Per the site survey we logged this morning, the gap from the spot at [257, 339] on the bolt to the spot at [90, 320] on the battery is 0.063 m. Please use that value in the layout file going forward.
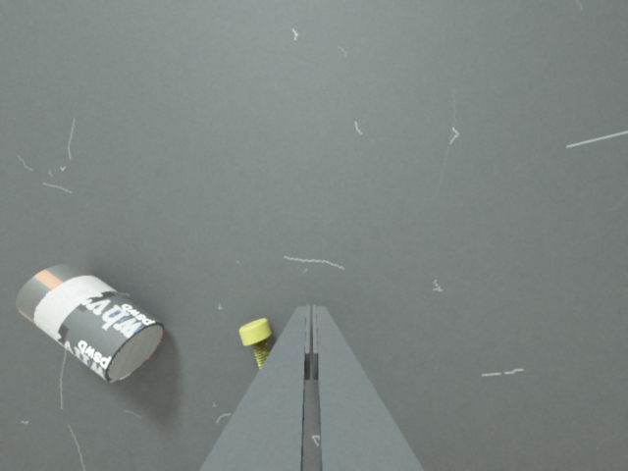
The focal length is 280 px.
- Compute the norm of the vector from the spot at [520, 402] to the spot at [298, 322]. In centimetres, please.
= 7.9
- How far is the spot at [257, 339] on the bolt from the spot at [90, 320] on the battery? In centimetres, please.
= 6.3
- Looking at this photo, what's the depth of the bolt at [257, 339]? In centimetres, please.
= 10.2
